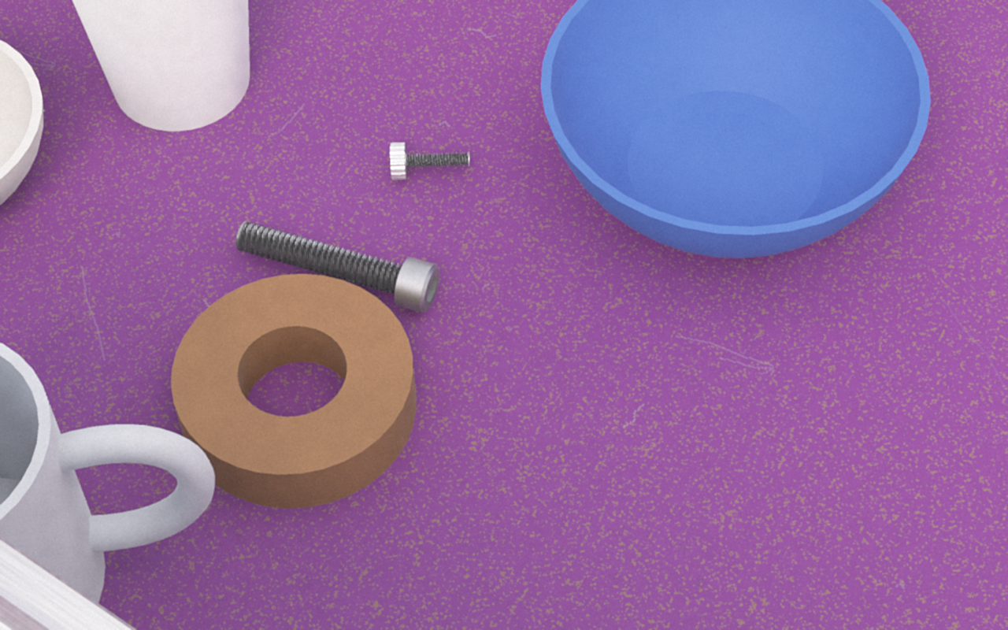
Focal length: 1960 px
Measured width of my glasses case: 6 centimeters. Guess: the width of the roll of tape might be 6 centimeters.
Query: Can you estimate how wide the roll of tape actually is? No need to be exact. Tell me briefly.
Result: roughly 7 centimeters
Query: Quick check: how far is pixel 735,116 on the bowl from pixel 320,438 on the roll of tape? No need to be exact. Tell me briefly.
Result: Around 19 centimeters.
